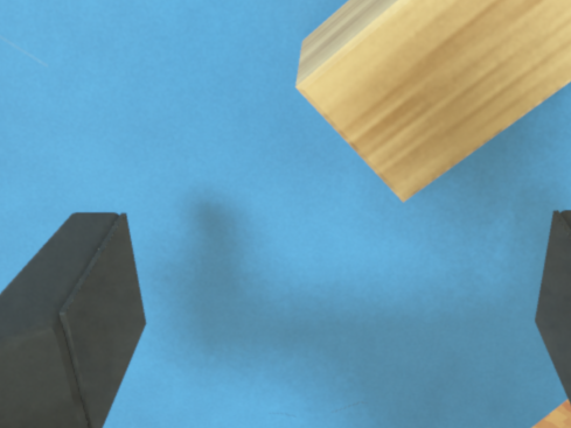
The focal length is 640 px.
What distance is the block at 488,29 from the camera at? Close to 9.4 cm.
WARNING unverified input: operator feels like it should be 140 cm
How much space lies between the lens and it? 9.4 cm from the camera.
